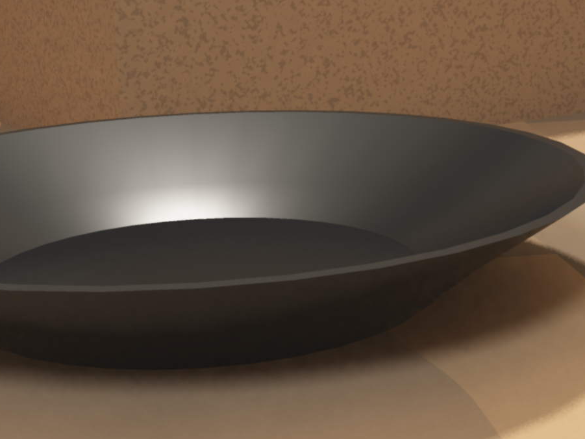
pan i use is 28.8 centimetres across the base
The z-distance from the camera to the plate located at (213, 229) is 31.4 centimetres.
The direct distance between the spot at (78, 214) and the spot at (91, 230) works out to 0.6 centimetres.
